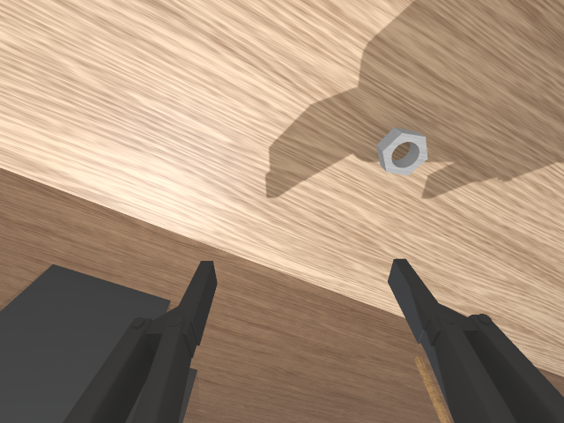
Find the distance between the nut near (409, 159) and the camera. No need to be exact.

17cm

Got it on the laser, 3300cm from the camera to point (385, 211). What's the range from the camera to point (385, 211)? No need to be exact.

That 3300cm doesn't fit this picture. I'd estimate 20cm.

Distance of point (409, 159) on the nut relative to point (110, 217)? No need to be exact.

141cm

